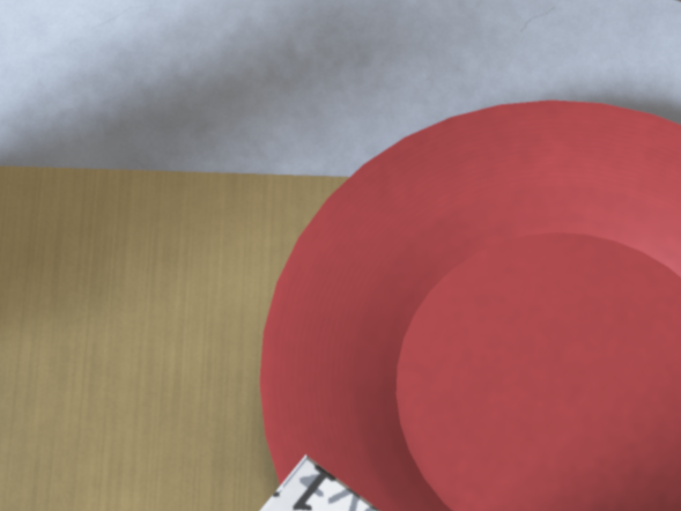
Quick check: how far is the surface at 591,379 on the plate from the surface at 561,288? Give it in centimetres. 2.7 cm
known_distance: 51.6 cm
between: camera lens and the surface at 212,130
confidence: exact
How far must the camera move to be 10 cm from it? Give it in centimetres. 41.6 cm
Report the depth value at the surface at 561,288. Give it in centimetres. 49.5 cm
